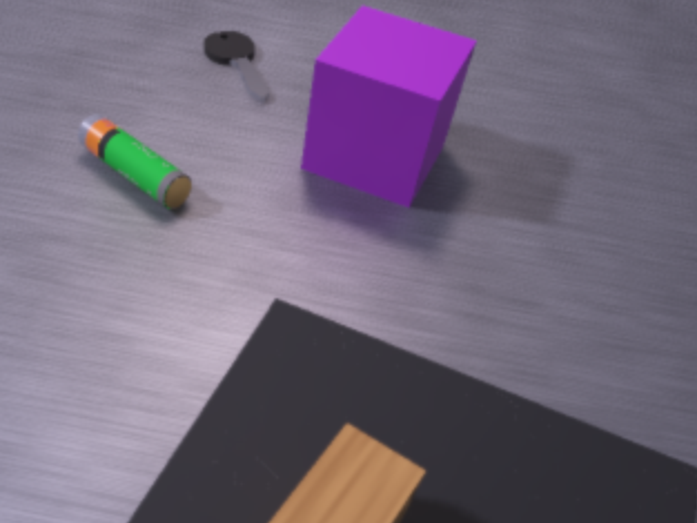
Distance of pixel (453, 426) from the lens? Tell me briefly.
The camera is 0.2m from pixel (453, 426).
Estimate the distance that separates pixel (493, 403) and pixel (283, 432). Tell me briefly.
Around 0.06m.
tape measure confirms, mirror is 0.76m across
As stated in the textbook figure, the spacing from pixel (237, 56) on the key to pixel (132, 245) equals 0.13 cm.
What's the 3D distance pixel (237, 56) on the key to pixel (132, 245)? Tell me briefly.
0.13 cm can't be right. It looks like about 0.13m.
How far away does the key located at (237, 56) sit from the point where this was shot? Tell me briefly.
Its depth is about 0.35m.
